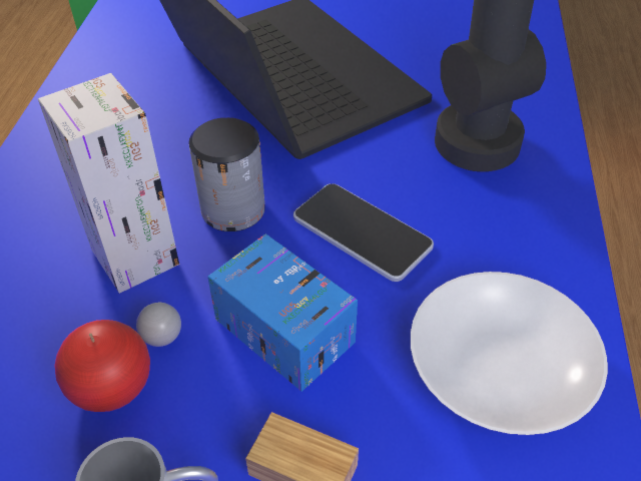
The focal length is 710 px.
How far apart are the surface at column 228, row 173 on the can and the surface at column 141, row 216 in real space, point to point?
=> 101 millimetres
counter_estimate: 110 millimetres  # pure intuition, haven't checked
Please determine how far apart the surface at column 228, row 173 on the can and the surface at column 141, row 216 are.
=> 101 millimetres
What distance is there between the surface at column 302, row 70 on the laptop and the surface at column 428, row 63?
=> 185 millimetres
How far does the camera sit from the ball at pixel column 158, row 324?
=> 675 millimetres
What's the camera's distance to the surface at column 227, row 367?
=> 688 millimetres
